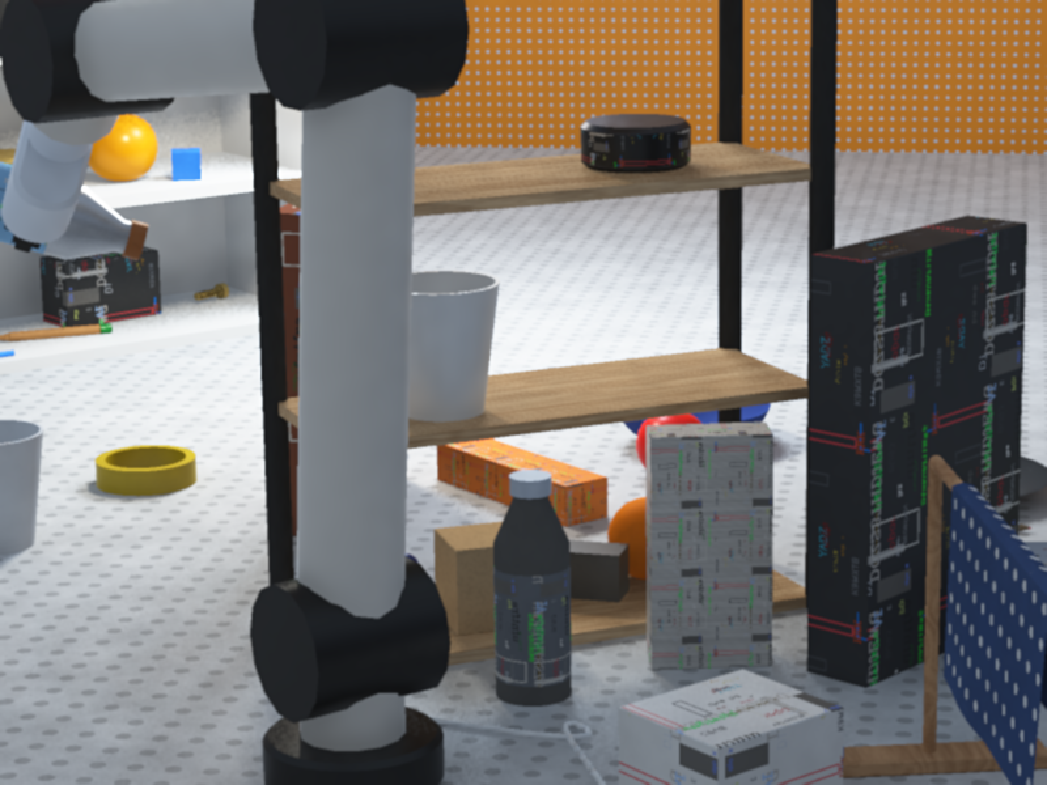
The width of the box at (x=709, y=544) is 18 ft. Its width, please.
18 ft can't be right. It looks like about 0.3 ft.

